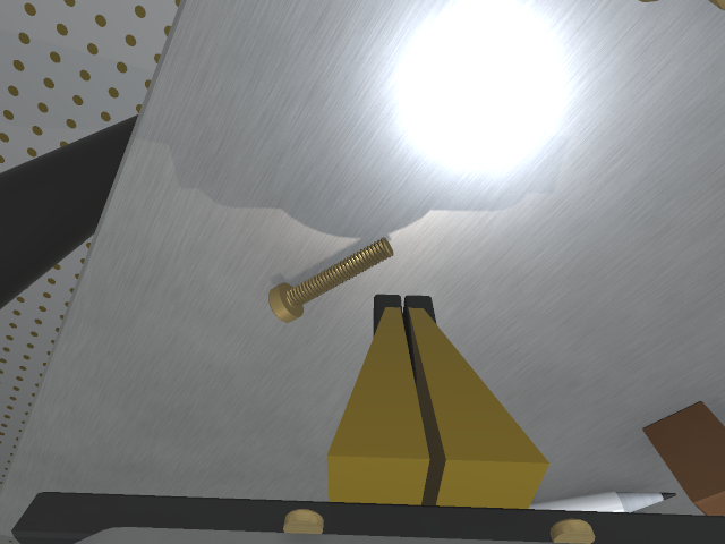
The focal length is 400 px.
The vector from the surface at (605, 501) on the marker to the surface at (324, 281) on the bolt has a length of 8.8 inches.
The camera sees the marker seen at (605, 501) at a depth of 9.3 inches.
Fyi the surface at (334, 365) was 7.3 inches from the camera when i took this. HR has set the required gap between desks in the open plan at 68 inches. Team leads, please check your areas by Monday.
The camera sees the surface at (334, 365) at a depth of 7.3 inches.
